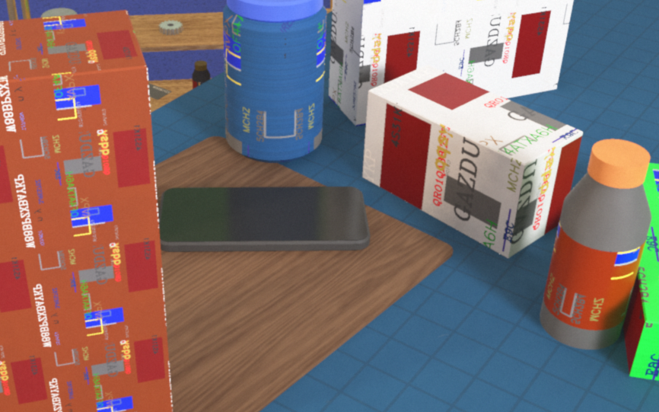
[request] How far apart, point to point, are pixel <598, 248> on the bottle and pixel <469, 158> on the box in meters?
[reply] Close to 0.126 meters.
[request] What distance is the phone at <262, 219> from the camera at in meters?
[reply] Roughly 0.646 meters from the viewpoint.
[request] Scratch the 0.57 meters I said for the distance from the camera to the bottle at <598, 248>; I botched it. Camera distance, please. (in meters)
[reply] Roughly 0.528 meters from the viewpoint.
